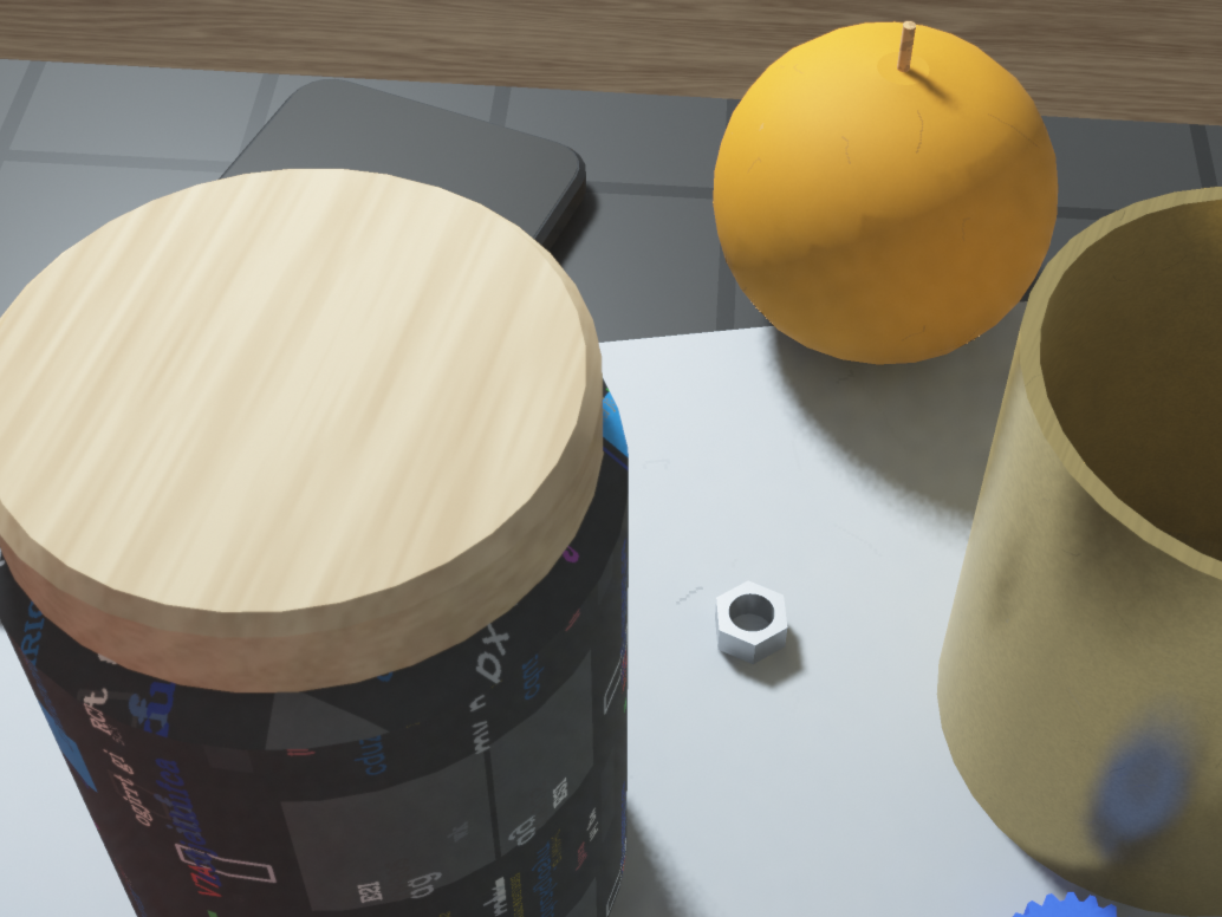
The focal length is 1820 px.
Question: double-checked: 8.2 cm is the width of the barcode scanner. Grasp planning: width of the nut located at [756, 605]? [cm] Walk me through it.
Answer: Distance from the camera ≈ 34.0 cm
Edge pixels: (715, 622), (786, 622)
Size in the image = 786 - 715 = 71 px
Real size = distance from the camera × size in the image / focal length = 34.0 × 71 / 1820 = 1.3 cm
